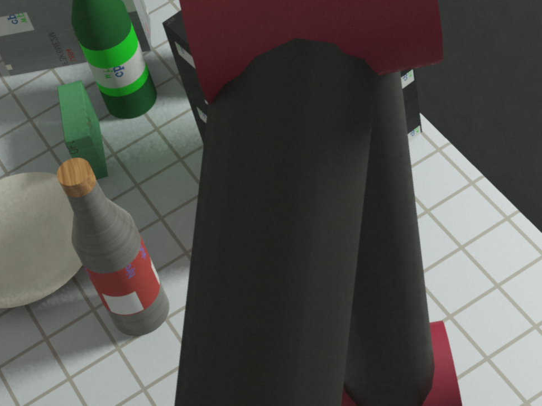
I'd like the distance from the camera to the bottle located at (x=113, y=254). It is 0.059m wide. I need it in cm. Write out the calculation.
Actual span ≈ 5.9 cm (given)
Opposite edges: (80, 260), (138, 231)
Apparent span = √((138 - 80)² + (260 - 231)²) = 65 px
Focal length ≈ 1260 px
Distance from the camera = focal length · actual span / apparent span = 1260 · 5.9 / 65 = 114.4 cm
